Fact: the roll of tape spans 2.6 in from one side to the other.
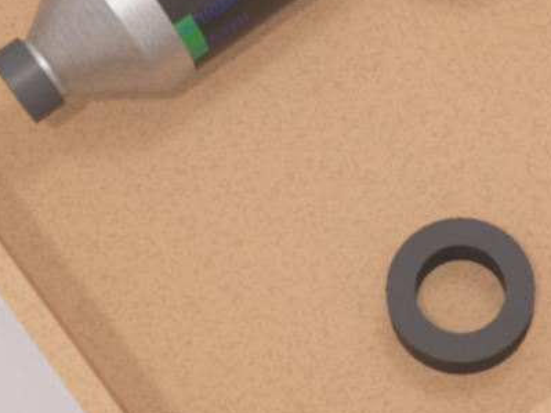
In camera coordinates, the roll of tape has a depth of 31 in.
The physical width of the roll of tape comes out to 2.6 in.
